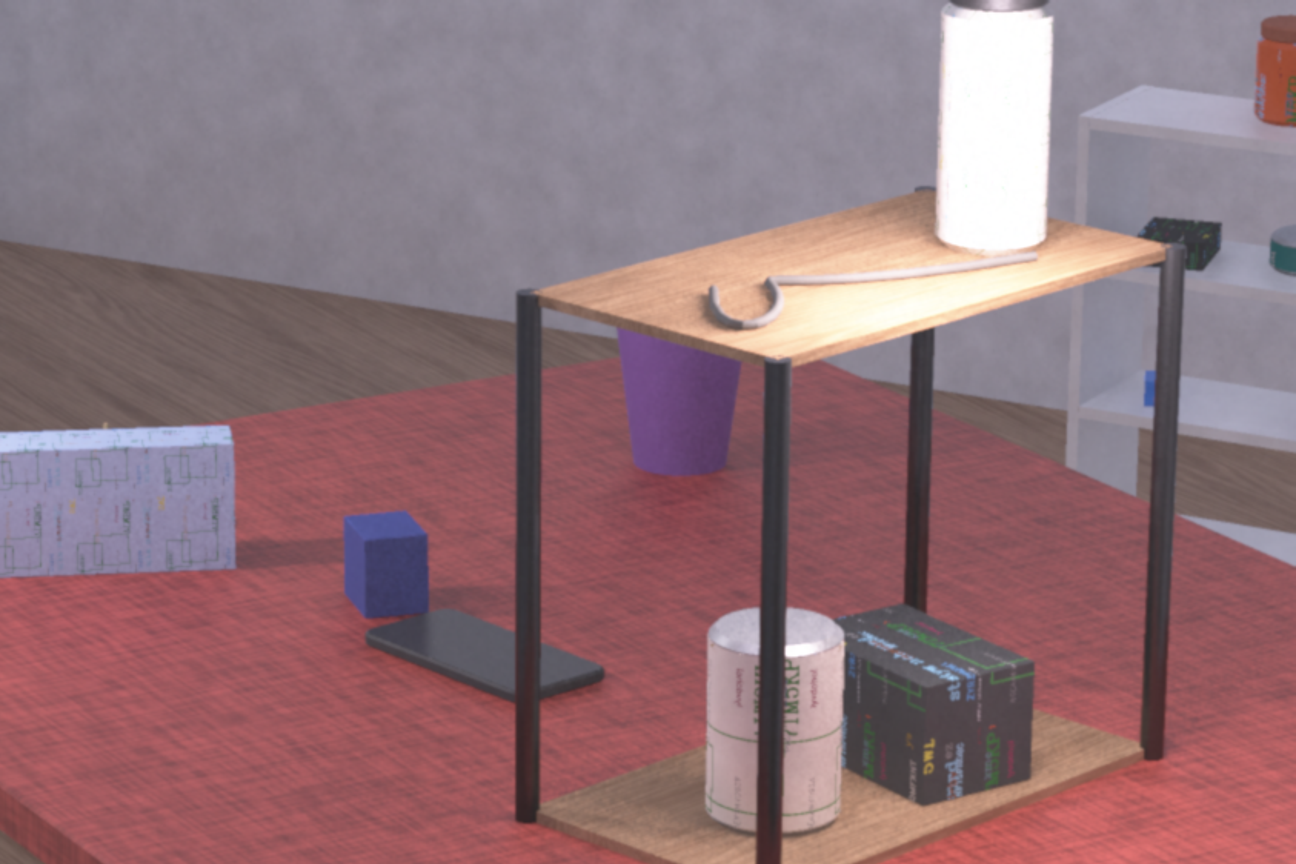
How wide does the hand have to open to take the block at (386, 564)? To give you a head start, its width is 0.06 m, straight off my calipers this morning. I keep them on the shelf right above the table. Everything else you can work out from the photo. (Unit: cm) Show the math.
Physical size = 6.0 cm (your figure)
Answer: 6.0 cm
